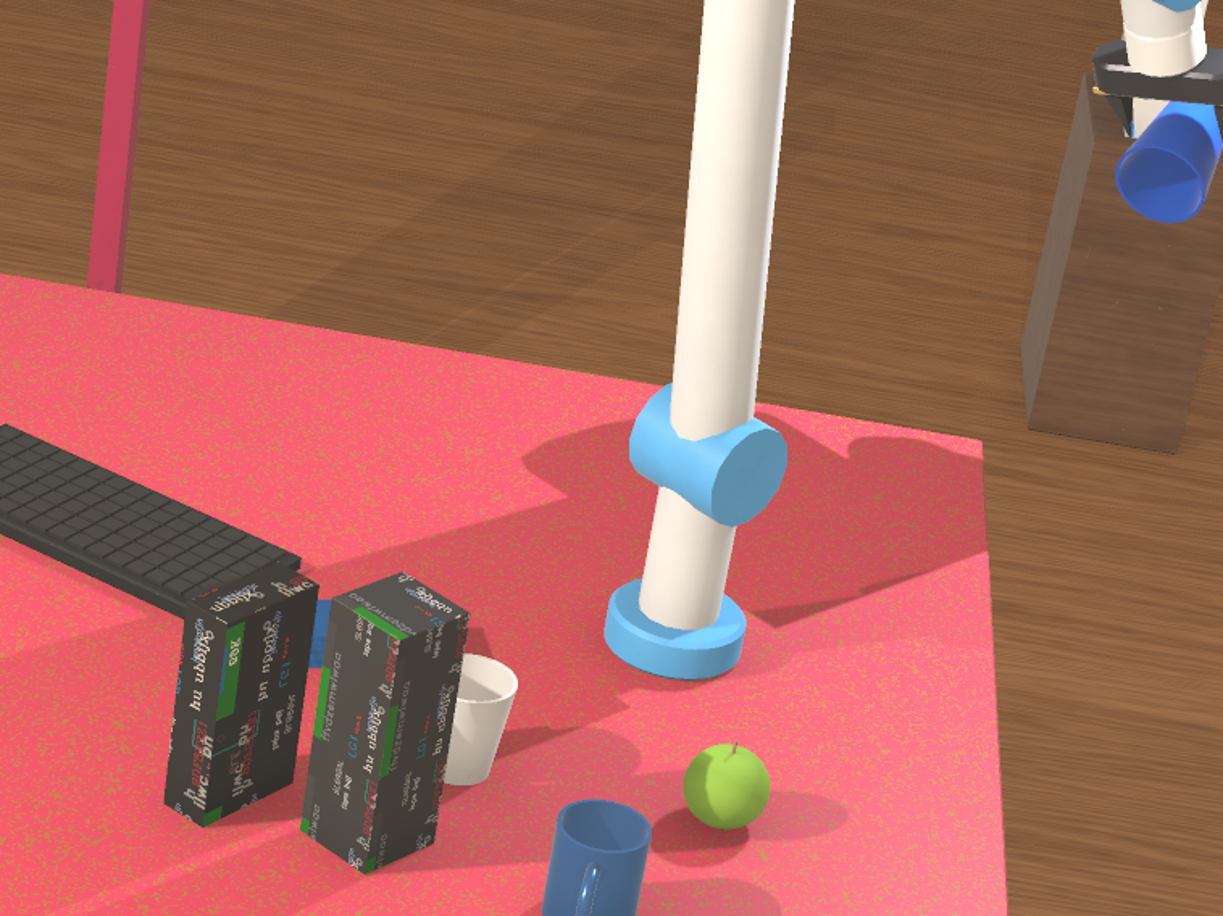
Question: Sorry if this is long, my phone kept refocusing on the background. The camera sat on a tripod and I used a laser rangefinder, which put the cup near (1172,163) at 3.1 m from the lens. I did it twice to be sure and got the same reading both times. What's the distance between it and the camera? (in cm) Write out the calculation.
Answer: Distance = 310.0 cm (from the question)
There's nothing to calculate: the depth is 310.0 cm.
